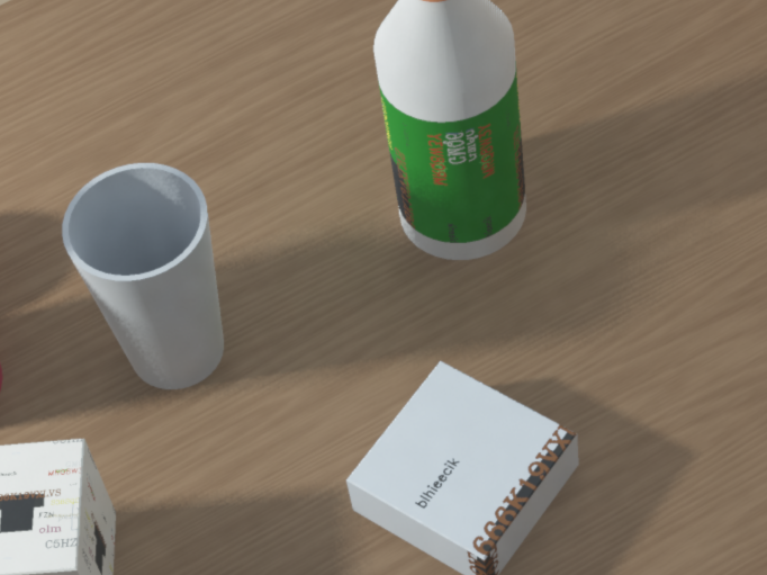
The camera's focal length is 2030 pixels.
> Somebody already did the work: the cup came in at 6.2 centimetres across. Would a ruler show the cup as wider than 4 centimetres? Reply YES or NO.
YES
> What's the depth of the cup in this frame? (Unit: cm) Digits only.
101.3
